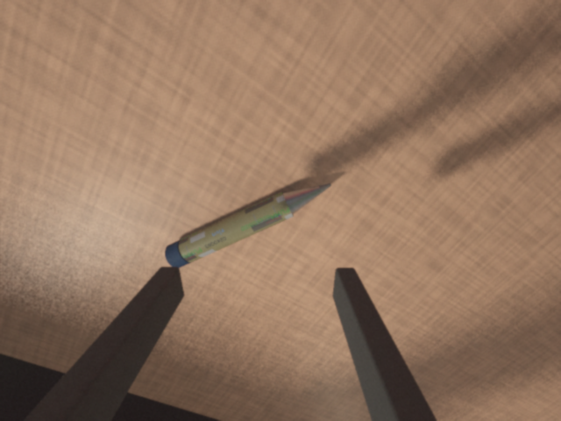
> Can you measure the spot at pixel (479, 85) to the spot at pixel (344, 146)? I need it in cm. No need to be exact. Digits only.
9
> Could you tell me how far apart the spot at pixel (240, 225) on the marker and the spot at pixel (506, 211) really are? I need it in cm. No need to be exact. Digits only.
20
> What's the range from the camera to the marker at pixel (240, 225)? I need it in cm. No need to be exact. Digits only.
14
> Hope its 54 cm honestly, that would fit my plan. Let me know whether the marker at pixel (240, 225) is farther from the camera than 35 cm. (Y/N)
N
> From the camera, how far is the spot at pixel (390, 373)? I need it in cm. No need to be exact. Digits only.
5
